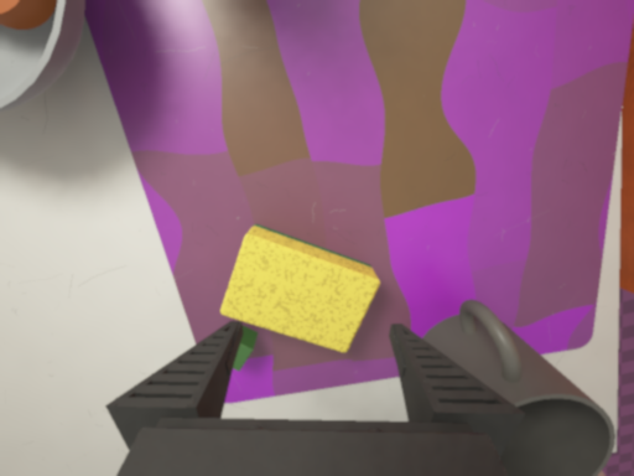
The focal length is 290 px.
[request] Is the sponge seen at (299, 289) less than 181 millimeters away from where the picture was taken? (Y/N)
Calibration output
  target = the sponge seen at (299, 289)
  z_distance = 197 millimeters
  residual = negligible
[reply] N
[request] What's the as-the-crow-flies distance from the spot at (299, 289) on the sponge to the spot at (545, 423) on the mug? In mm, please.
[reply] 211 millimeters
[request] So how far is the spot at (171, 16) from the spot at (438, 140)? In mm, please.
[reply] 190 millimeters
